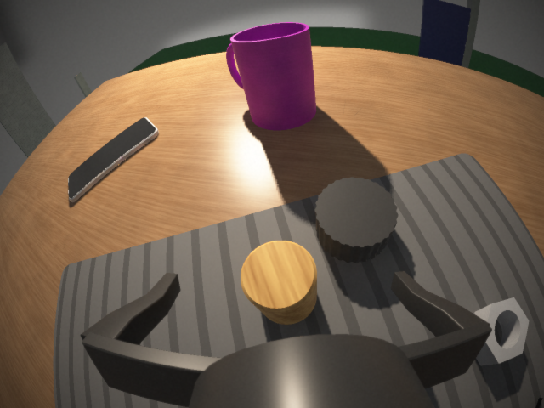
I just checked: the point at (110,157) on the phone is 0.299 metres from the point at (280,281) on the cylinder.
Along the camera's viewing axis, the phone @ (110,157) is 0.278 metres out.
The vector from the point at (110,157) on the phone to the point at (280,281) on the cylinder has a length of 0.299 metres.
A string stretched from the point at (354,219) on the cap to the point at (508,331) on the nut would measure 0.14 metres.
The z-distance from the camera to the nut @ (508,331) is 0.089 metres.
